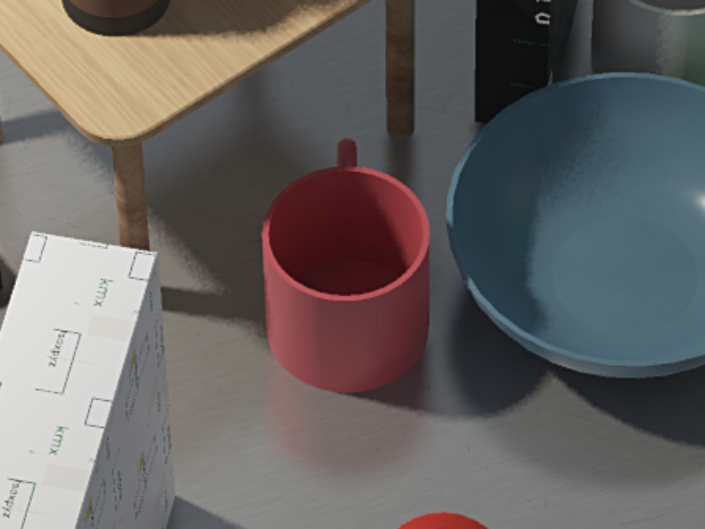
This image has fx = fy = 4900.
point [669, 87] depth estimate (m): 2.46
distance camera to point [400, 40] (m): 2.44
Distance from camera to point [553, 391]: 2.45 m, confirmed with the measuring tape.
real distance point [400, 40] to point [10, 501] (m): 0.41
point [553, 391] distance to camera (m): 2.45
